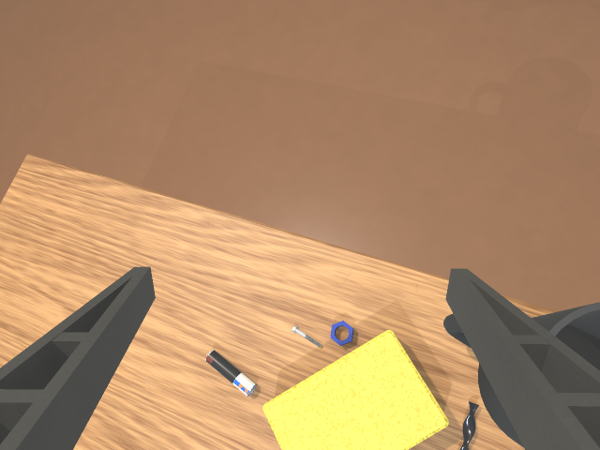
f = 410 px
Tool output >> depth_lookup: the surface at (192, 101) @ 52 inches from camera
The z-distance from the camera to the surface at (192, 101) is 52 inches.
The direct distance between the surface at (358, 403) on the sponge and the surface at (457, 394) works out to 3 inches.
